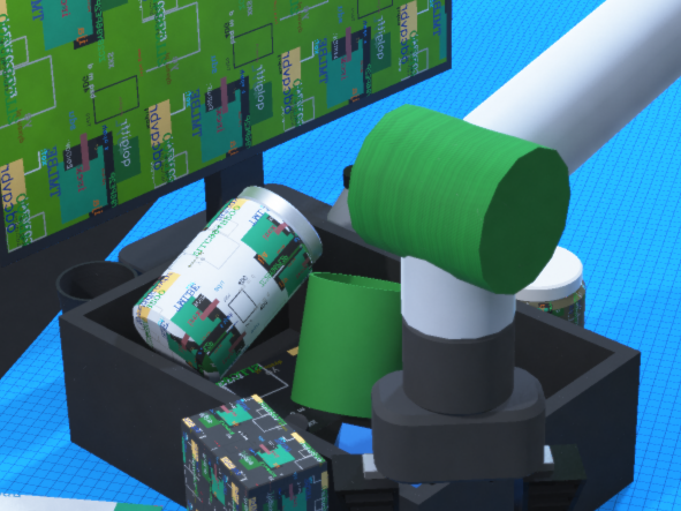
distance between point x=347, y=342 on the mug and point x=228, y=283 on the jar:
10.3 cm.
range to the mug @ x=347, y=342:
149.2 cm.
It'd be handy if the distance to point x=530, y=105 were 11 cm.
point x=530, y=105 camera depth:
104.5 cm.
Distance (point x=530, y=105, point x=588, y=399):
43.4 cm.
